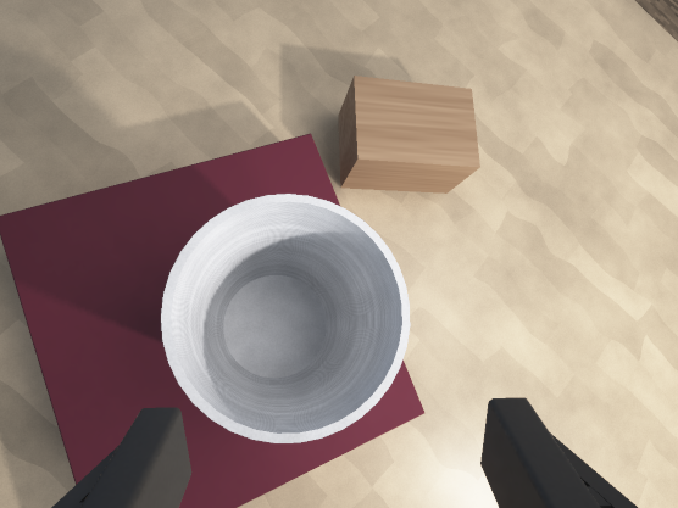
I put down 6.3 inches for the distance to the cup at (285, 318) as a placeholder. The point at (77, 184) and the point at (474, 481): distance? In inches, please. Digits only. 12.3
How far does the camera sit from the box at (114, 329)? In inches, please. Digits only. 8.1
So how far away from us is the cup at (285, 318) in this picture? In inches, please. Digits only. 8.7
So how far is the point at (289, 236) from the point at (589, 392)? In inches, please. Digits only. 10.2
